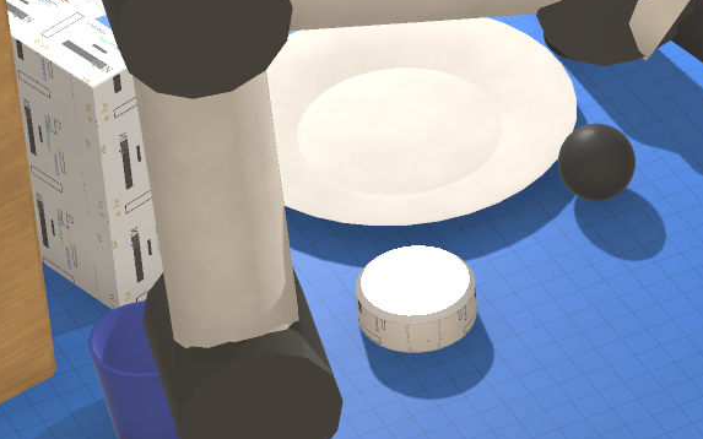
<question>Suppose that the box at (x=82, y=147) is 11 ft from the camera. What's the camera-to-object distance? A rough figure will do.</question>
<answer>11 ft</answer>
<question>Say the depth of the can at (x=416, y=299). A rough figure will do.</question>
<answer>11 ft</answer>
